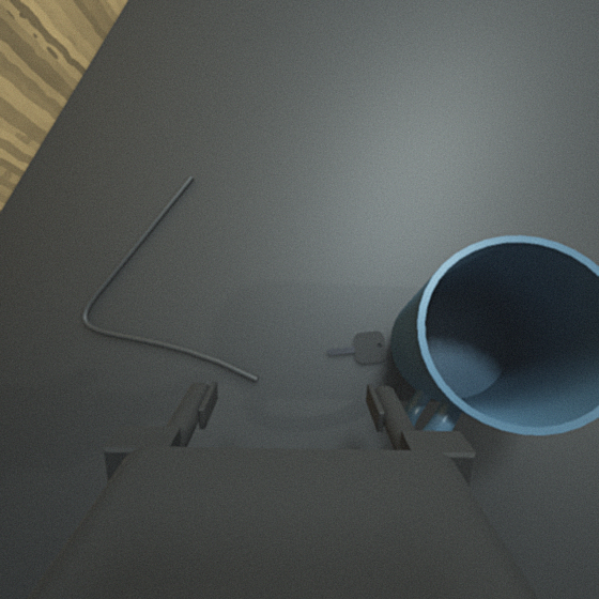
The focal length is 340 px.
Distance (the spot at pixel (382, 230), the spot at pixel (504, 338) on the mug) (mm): 121
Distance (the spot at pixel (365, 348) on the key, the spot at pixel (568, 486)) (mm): 159
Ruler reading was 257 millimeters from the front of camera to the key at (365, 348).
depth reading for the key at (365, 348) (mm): 257
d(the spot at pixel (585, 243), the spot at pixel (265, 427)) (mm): 277
